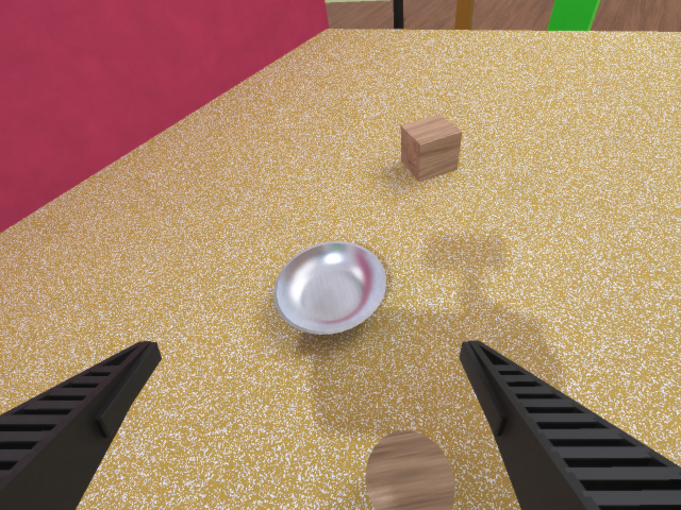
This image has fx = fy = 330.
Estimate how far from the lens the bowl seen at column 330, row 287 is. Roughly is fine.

13 in.

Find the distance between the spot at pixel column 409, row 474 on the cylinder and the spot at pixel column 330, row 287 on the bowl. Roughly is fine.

7 in.

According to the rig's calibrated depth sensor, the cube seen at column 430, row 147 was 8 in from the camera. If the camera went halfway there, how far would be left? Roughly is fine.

4 in.

